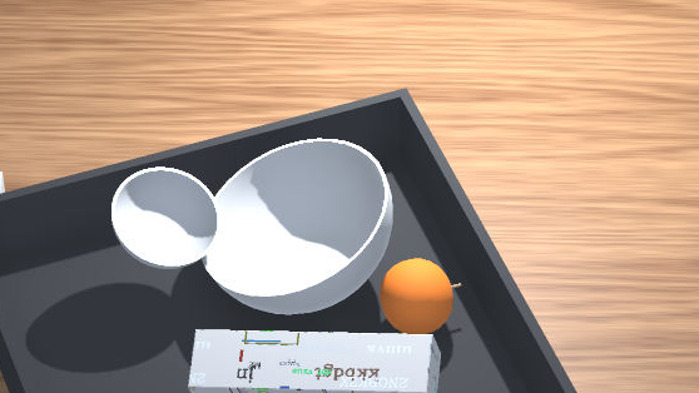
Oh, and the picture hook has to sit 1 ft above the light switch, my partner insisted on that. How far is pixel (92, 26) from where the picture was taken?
9 ft.
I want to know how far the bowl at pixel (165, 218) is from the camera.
The bowl at pixel (165, 218) sits about 8.2 ft away.
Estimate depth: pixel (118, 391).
It's 8 ft away.
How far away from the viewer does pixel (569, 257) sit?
Maybe 8.4 ft.
